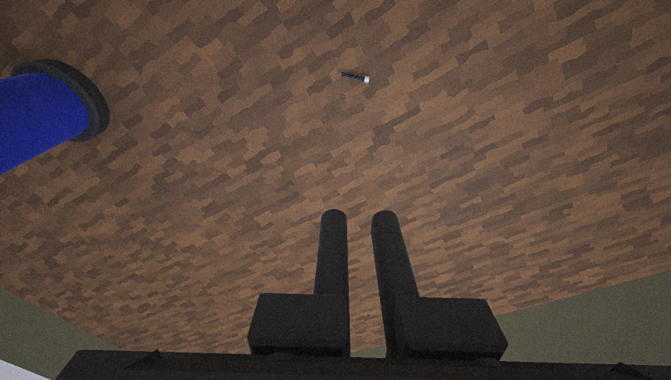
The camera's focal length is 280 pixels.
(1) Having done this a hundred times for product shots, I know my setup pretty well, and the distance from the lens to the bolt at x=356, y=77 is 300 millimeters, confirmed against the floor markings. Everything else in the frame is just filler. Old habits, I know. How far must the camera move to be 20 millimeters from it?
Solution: 280 millimeters
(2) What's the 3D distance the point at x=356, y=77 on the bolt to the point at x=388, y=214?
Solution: approximately 239 millimeters
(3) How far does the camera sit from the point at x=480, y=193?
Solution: approximately 385 millimeters
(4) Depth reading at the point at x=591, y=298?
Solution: approximately 1991 millimeters
